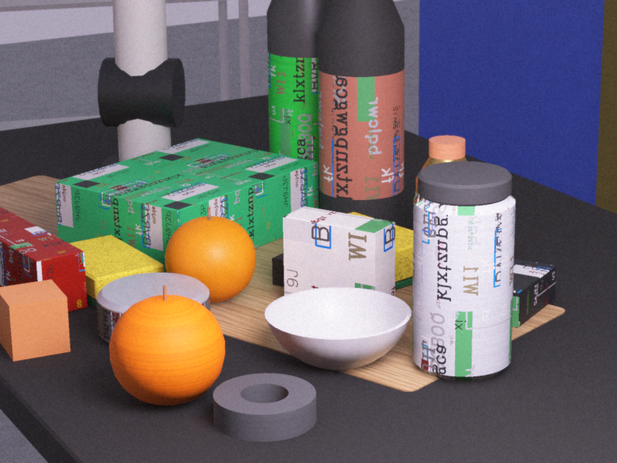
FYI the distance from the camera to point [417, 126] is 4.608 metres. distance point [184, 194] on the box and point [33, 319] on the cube 0.236 metres
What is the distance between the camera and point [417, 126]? 4.608 metres
